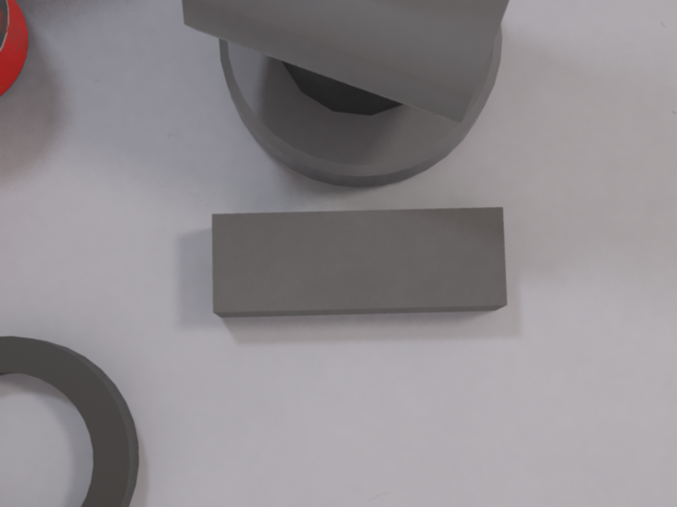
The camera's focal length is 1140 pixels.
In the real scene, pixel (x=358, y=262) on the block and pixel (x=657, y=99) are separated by 16.3 cm, point to point.
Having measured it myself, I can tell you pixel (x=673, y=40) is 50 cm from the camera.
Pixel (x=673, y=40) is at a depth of 50 cm.
